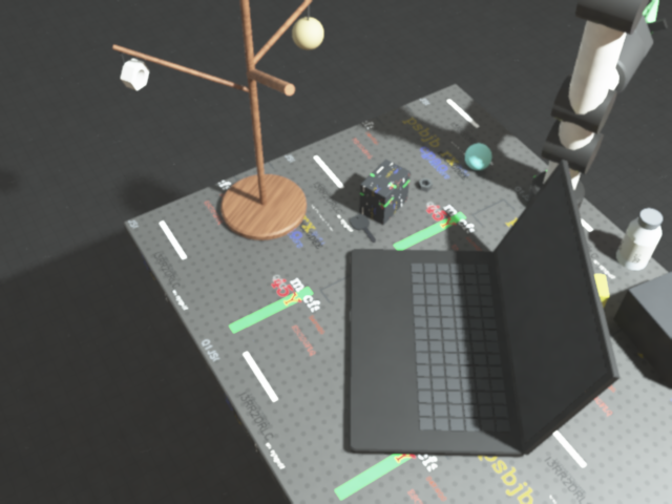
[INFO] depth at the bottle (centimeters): 108.7
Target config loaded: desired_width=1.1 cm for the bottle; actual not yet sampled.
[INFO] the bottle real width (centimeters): 4.2
